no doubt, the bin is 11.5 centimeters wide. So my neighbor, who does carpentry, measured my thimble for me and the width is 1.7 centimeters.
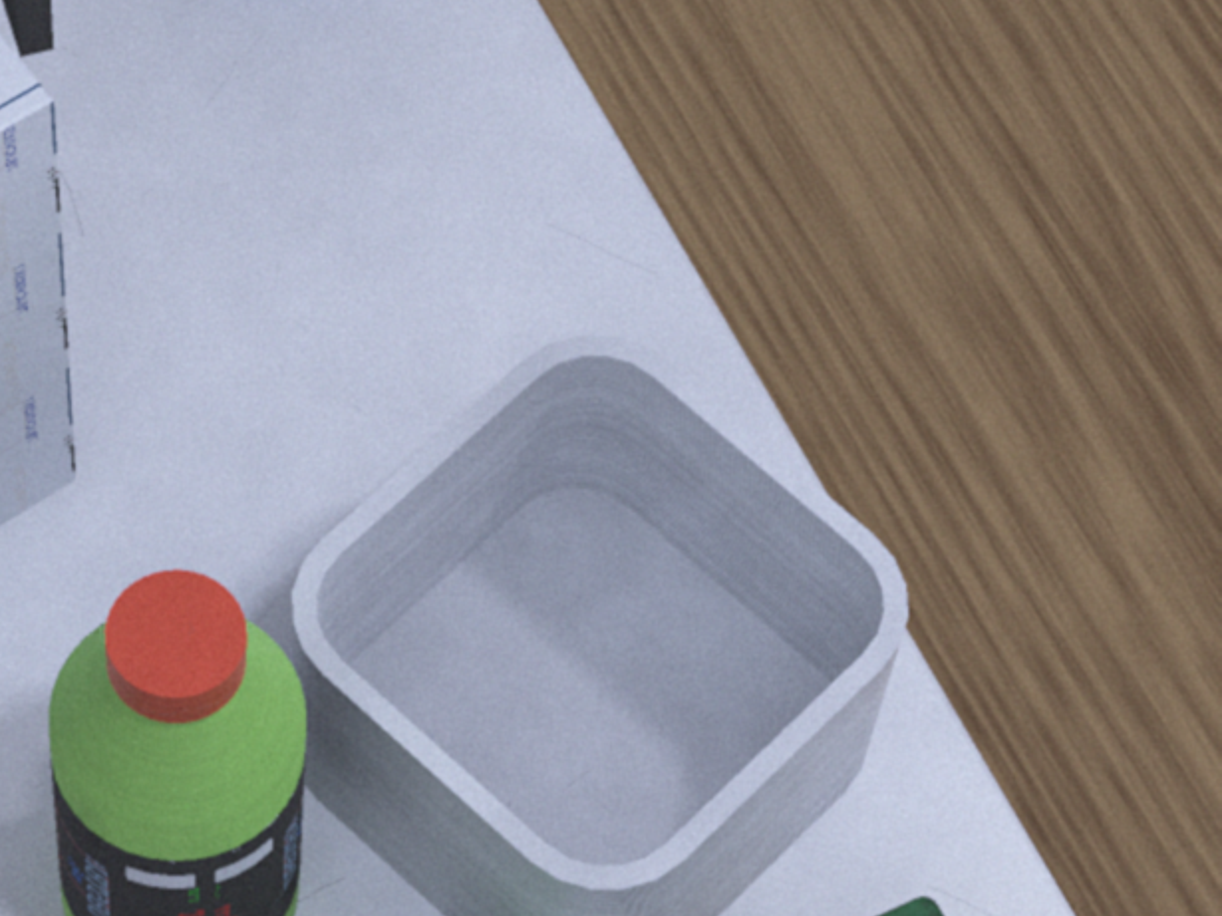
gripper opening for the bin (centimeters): 11.5
